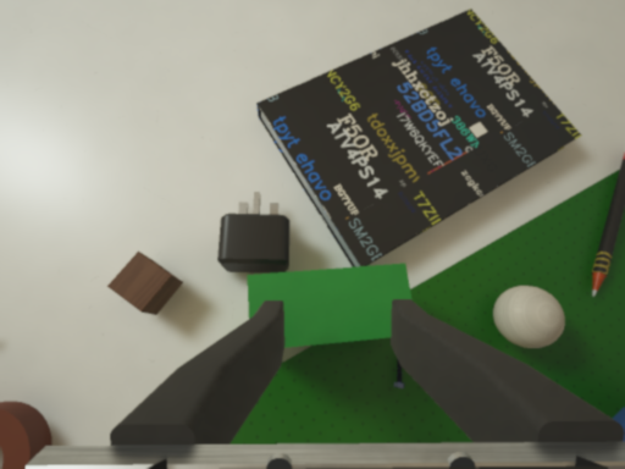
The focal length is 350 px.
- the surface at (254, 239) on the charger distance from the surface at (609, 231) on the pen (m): 0.268
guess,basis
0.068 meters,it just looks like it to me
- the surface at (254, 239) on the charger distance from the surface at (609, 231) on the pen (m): 0.268
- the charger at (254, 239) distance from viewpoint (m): 0.217
